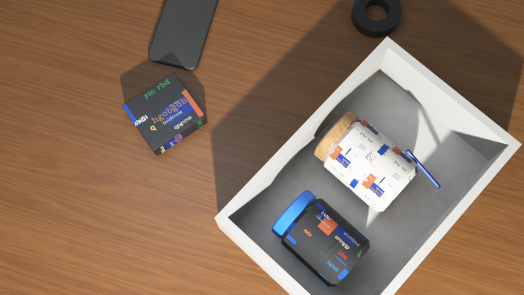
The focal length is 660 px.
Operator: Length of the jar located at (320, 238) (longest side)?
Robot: It comes to about 0.098 m.
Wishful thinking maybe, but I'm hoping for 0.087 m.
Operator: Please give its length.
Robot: That's around 0.098 m.
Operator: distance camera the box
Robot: The depth is 0.82 m.
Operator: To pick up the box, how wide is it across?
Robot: roughly 0.077 m
